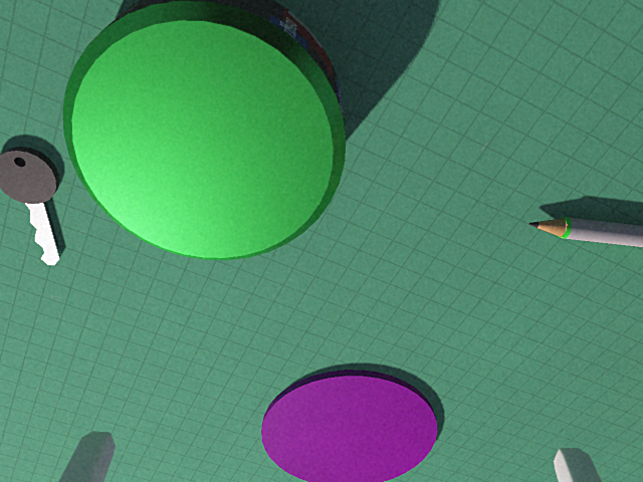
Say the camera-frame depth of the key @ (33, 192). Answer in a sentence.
In camera coordinates, the key @ (33, 192) has a depth of 0.21 m.
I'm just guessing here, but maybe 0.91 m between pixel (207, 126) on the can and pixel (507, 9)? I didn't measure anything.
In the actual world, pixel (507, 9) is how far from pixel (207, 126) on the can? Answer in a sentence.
The 3D distance between pixel (207, 126) on the can and pixel (507, 9) comes to 0.1 m.
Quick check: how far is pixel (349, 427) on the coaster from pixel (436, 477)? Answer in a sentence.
The Euclidean distance from pixel (349, 427) on the coaster to pixel (436, 477) measures 0.07 m.
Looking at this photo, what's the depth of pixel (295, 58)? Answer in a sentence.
The distance from the camera to pixel (295, 58) is 0.16 m.
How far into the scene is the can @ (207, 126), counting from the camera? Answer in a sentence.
Seen from the camera, the can @ (207, 126) lies at a depth of 0.17 m.
